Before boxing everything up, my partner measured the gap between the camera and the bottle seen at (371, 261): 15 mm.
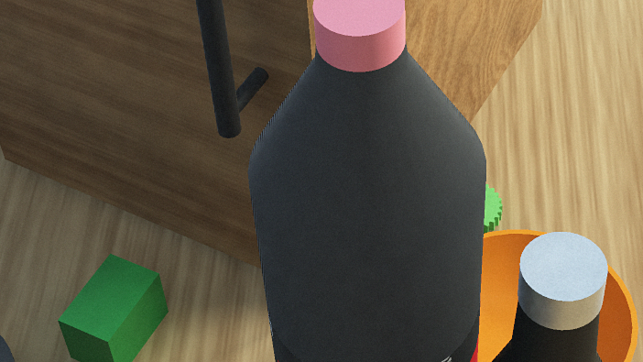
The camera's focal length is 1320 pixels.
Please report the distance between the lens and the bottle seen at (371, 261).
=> 15 mm can't be right. It looks like about 459 mm.
